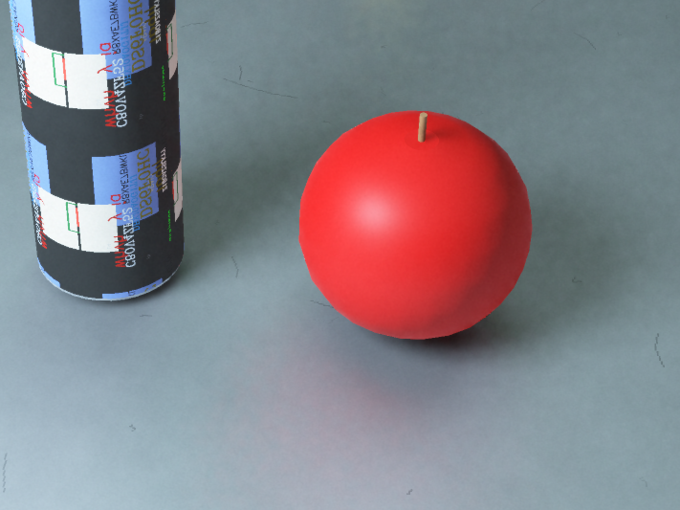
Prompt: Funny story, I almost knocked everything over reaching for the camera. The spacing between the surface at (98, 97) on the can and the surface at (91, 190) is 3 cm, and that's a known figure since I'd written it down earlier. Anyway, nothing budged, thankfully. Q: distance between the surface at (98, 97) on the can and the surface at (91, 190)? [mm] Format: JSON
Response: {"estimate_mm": 30}

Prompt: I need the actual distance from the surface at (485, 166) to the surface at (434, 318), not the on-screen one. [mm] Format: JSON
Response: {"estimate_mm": 40}

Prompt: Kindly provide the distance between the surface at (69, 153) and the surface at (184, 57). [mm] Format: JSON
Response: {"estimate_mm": 133}

